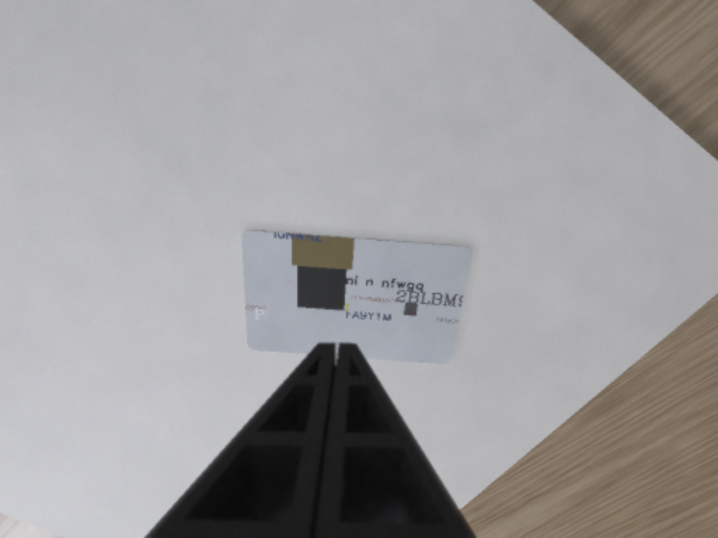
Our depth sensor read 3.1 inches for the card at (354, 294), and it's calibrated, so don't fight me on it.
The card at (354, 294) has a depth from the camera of 3.1 inches.
